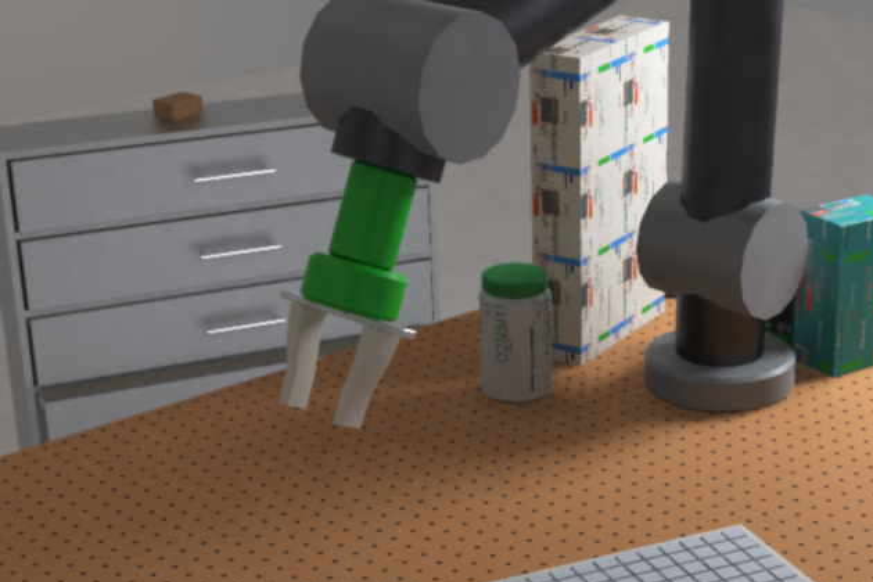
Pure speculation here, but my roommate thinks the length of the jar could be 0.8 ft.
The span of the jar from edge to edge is 0.2 ft.
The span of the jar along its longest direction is 0.4 ft.
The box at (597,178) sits 6.4 ft from the camera.
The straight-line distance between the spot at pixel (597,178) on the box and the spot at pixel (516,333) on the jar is 0.6 ft.
